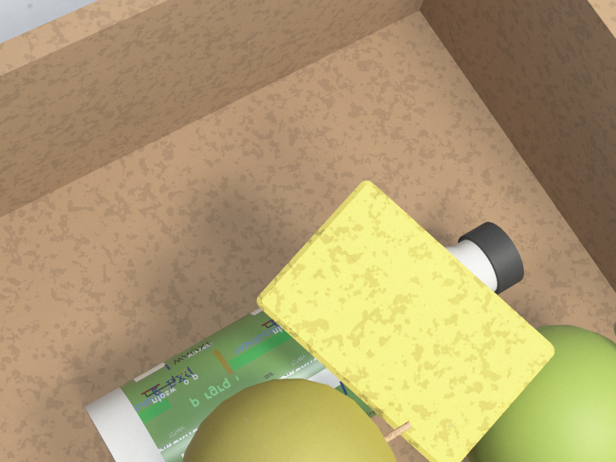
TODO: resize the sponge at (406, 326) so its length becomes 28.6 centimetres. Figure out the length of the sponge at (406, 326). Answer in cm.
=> 9.3
